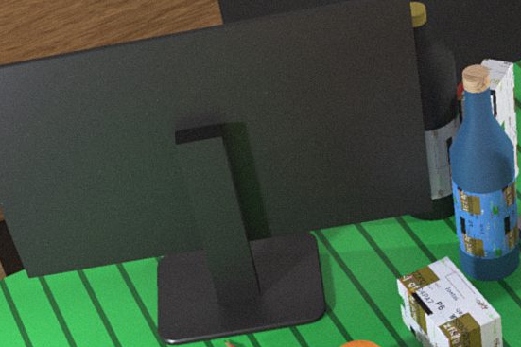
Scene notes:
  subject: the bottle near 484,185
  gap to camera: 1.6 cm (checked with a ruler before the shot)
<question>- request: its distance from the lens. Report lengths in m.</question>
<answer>That 1.6 cm doesn't fit this picture. I'd estimate 1.57 metres.</answer>
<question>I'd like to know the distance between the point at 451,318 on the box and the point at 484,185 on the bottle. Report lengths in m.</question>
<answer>It's about 0.16 metres.</answer>
